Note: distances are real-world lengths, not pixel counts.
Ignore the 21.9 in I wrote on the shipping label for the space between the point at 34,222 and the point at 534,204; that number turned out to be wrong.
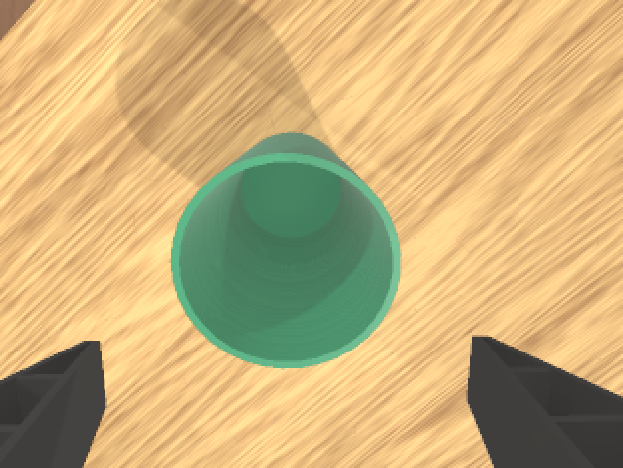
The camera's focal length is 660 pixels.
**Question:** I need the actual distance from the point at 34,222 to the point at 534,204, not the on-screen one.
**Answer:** My estimate is 10.2 in.

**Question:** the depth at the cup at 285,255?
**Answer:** Its depth is about 12.7 in.

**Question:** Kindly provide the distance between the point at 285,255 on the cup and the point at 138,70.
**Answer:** Around 4.5 in, point to point.

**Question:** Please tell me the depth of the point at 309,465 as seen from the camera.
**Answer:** I'd say 15.4 in.

